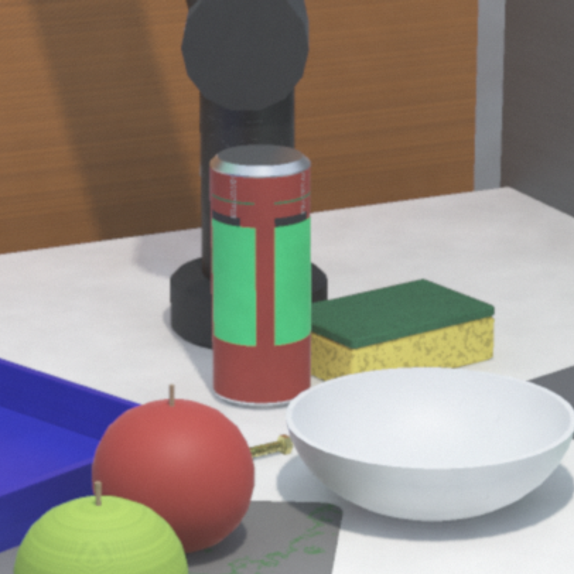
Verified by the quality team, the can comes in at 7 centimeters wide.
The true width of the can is 7 centimeters.
